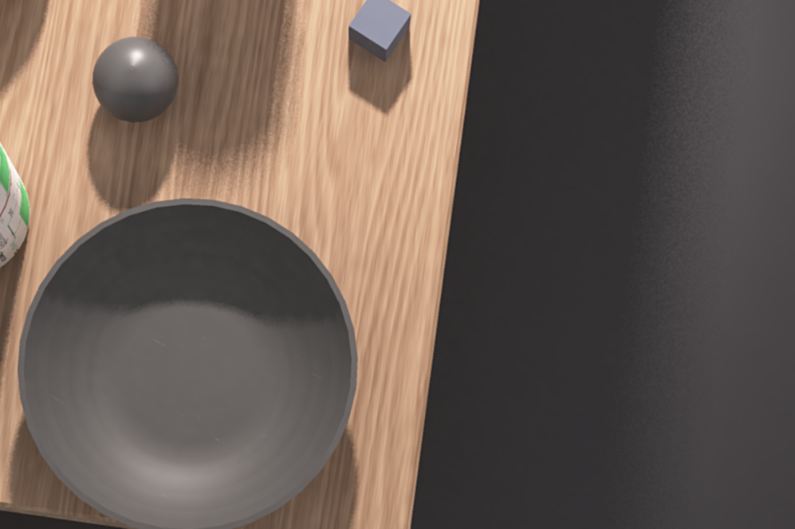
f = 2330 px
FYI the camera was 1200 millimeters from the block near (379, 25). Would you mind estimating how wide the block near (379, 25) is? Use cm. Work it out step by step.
Depth ≈ 120.0 cm (from the question)
Edges: (358, 12), (400, 39)
Size in pixels = √((400 − 358)² + (39 − 12)²) = 50 px
Actual size = depth × size in pixels ÷ focal length = 120.0 × 50 ÷ 2330 = 2.6 cm
